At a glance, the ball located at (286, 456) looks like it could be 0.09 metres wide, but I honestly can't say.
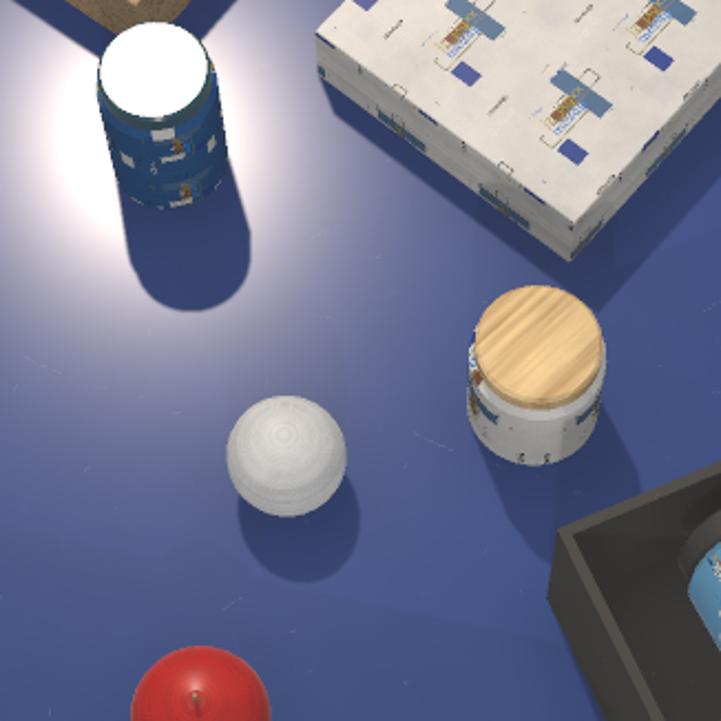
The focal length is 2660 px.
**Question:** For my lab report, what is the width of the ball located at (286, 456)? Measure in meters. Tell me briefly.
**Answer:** Approximately 0.07 metres.

